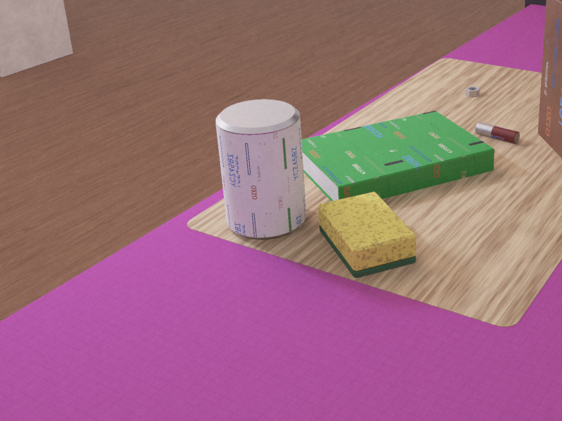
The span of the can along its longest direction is 5in.
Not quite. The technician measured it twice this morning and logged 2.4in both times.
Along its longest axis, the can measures 2.4in.
